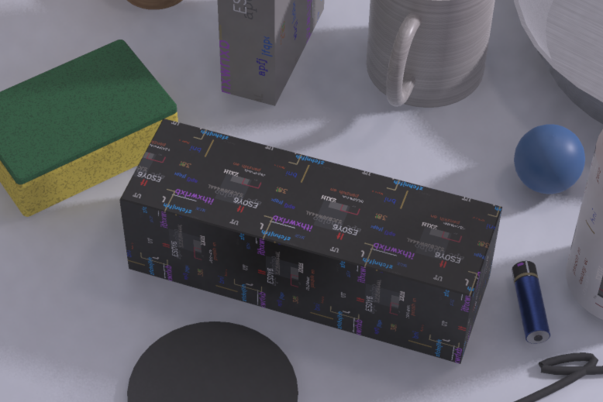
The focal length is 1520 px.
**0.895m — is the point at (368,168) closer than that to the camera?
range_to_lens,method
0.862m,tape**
Yep.

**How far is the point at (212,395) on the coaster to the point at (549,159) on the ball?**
Roughly 0.223m.

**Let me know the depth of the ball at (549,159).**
Roughly 0.823m.

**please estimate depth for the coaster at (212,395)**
Roughly 0.761m.

